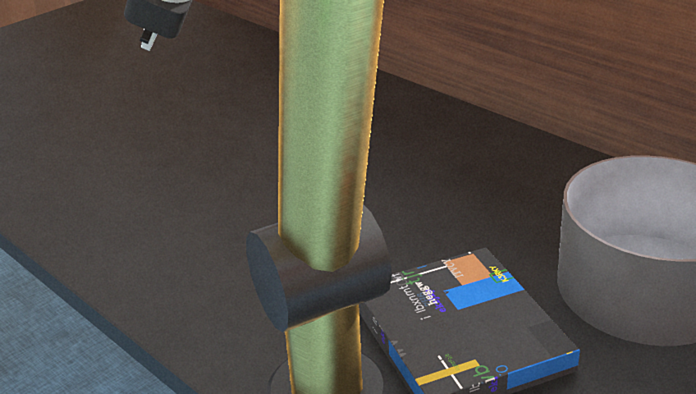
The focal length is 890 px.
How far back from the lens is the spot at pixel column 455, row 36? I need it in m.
1.285 m

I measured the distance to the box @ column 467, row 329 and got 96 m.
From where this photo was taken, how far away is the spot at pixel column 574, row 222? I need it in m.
0.78 m

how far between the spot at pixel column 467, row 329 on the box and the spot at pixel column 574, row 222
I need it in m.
0.133 m

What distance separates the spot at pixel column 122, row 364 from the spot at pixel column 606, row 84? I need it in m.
1.093 m

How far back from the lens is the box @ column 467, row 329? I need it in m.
96 m can't be right. It looks like about 0.77 m.

